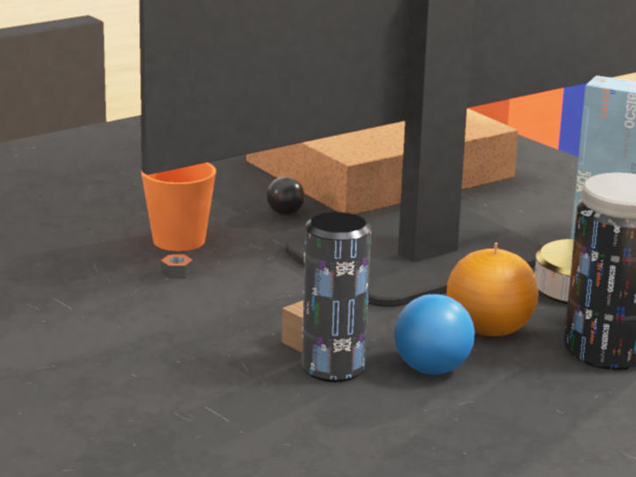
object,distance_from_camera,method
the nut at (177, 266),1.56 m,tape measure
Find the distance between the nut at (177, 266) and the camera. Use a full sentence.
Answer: Measured from the camera, the nut at (177, 266) is 1.56 m away.
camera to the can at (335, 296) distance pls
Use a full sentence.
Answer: Measured from the camera, the can at (335, 296) is 1.33 m away.
